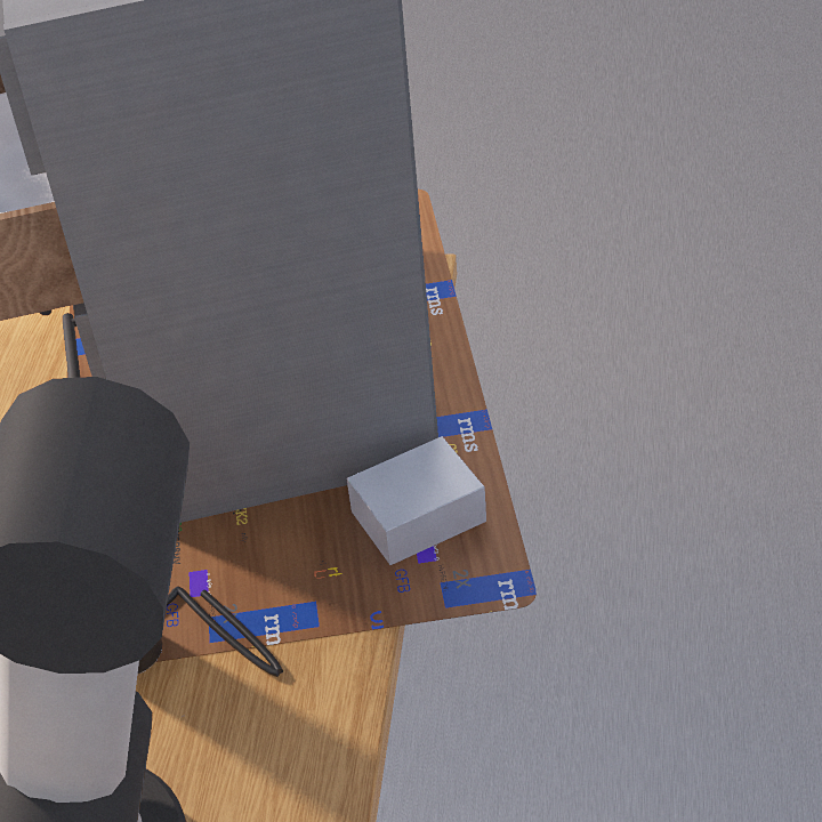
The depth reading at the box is 1.17 meters.
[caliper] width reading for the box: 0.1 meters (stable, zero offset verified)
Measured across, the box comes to 0.1 meters.
